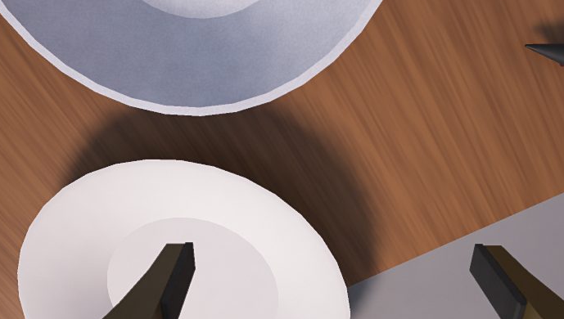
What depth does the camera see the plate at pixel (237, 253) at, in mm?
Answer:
Around 183 mm.
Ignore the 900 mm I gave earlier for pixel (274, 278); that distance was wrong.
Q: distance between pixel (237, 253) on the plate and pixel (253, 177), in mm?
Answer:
Around 37 mm.
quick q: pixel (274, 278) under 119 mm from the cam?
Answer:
No.
